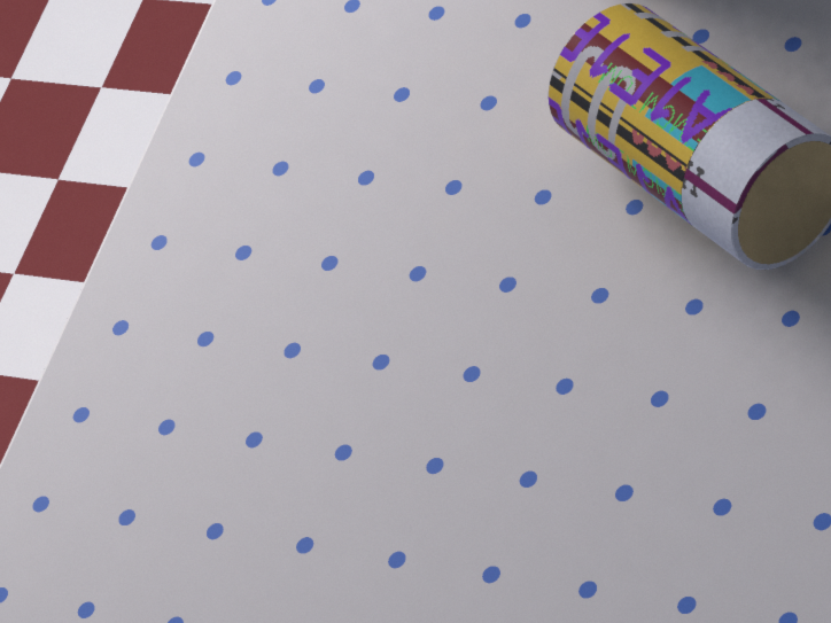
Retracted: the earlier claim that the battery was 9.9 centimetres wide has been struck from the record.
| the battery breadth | 2.6 centimetres. |
